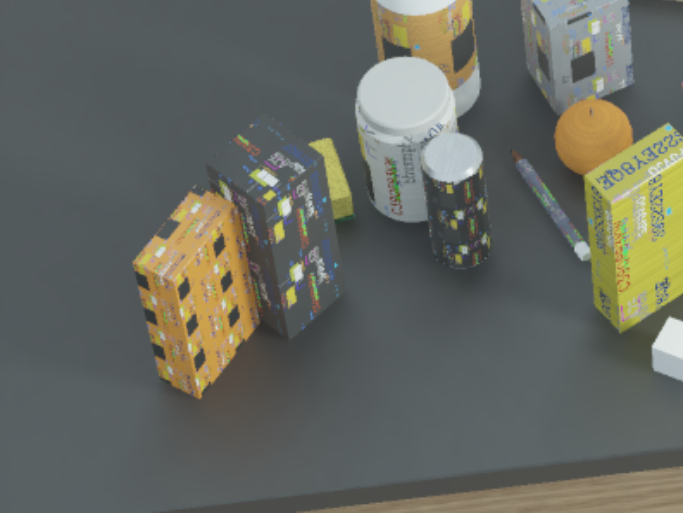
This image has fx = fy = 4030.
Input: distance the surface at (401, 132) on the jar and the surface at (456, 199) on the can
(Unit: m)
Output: 0.08 m.
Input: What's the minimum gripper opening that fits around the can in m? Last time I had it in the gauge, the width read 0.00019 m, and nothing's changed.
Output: I think there's been a mix-up: it looks like 0.05 m, not 0.00019 m.
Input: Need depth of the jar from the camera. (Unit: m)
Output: 3.46 m.
